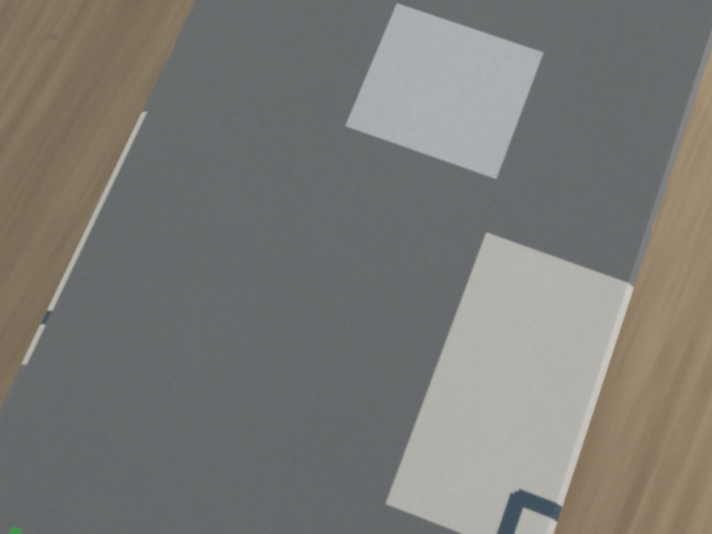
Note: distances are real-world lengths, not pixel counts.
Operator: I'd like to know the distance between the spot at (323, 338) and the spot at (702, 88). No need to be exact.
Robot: 30 centimetres.
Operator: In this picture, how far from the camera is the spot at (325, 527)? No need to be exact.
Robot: 14 centimetres.
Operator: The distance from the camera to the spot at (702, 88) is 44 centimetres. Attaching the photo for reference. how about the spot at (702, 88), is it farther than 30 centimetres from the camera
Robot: Yes.
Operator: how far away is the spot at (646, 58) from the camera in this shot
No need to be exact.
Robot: 16 centimetres.
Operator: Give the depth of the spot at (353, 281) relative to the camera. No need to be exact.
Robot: 15 centimetres.
